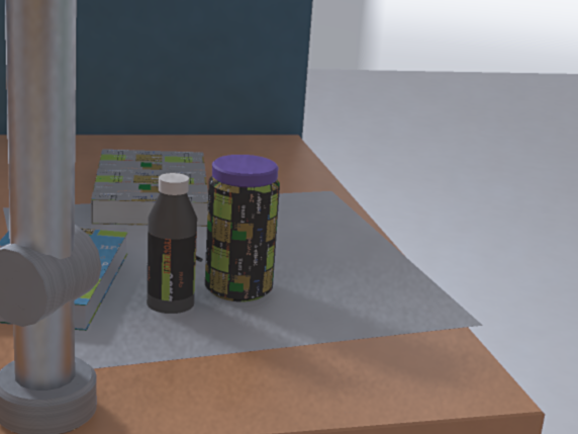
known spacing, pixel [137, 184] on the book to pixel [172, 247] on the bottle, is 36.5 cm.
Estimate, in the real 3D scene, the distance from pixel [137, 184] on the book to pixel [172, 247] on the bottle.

36.5 cm

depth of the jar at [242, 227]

roughly 112.9 cm

